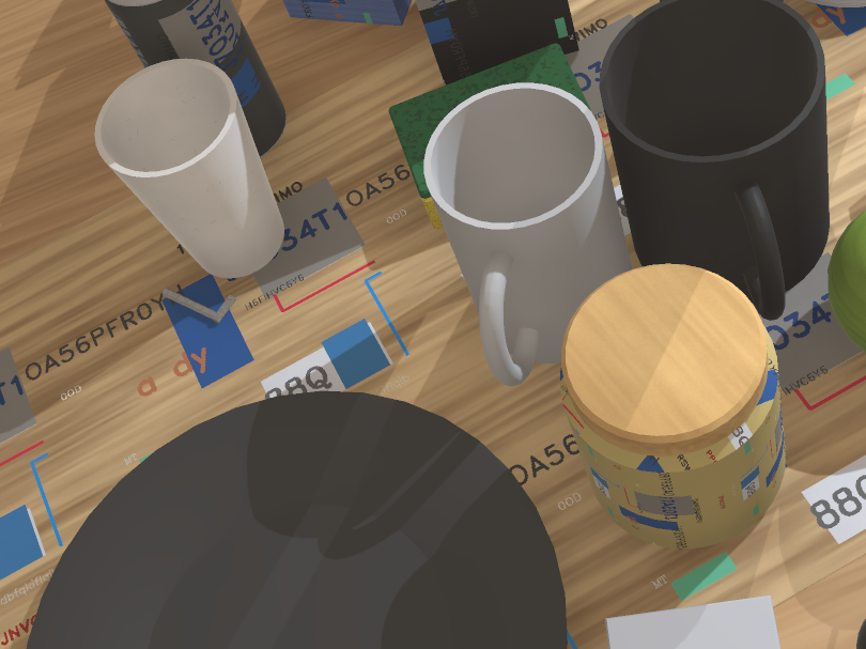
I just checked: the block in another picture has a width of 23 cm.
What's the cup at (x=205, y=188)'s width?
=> 6 cm
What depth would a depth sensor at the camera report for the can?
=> 70.3 cm
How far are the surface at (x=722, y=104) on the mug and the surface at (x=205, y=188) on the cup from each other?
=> 24.2 cm
